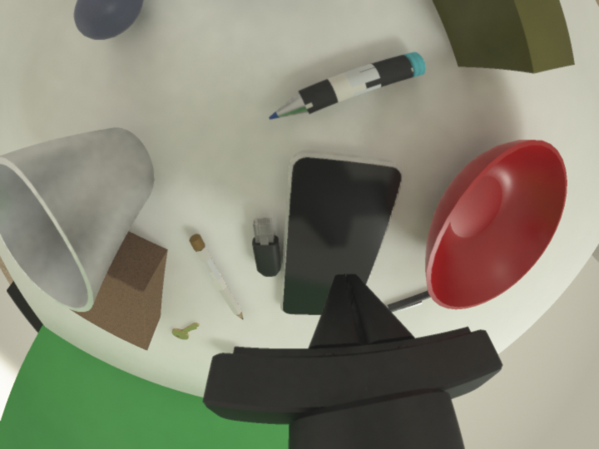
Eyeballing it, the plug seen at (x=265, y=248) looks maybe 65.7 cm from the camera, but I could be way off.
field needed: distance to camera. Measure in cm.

15 cm

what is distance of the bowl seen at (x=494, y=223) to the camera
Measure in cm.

15.3 cm

